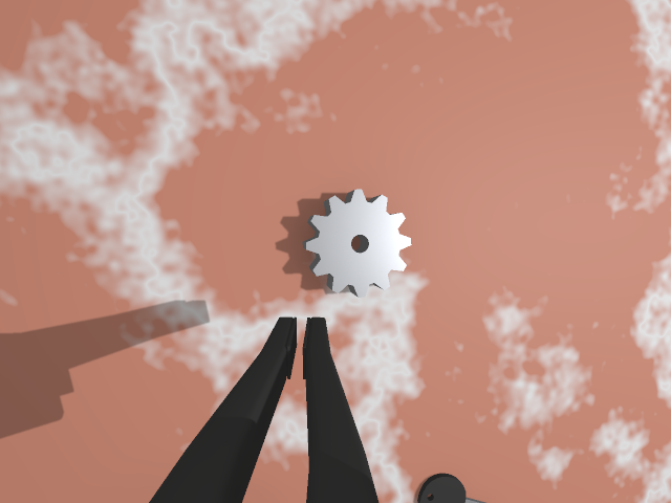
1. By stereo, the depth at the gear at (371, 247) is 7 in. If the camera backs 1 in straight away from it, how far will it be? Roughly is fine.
That would be 8 in.
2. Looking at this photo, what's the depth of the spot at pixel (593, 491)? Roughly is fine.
9 in from the camera.
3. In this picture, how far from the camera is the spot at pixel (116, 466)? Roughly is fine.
7 in from the camera.
